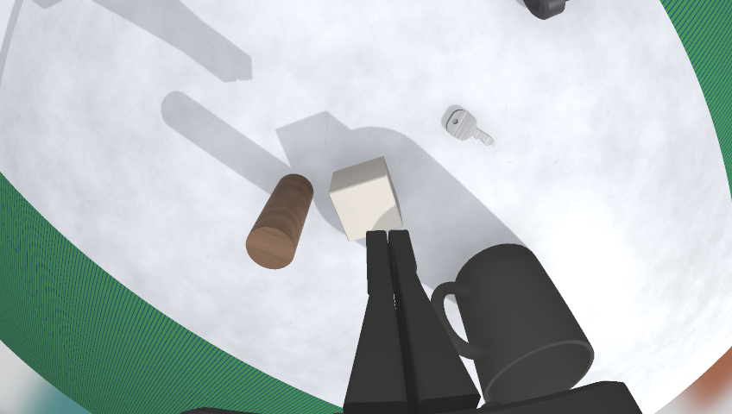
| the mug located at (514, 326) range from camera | 197 mm |
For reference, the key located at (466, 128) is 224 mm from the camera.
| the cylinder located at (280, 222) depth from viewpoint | 183 mm |
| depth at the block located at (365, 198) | 211 mm |
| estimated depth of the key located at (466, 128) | 224 mm |
